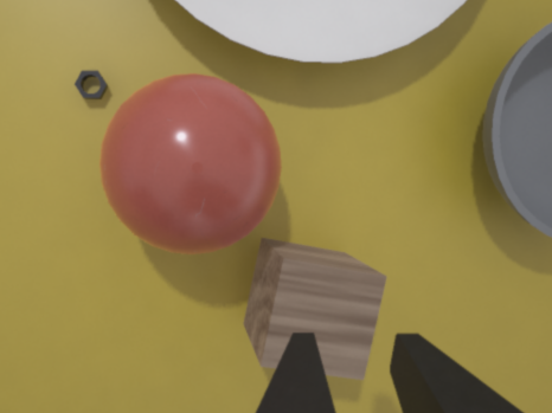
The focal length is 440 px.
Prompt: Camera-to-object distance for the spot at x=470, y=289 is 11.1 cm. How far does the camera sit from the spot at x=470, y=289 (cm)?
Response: I'll go with the given 11.1 cm.

